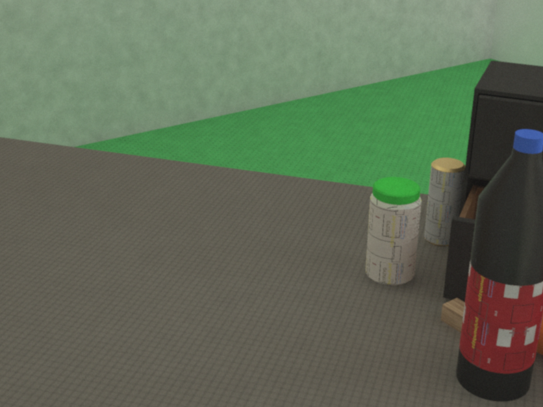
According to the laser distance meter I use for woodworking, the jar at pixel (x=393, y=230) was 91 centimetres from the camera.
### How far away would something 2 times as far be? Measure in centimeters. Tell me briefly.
That comes to 182 centimetres.

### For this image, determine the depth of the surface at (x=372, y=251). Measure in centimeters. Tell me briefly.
The camera is separated from the surface at (x=372, y=251) by 94 centimetres.

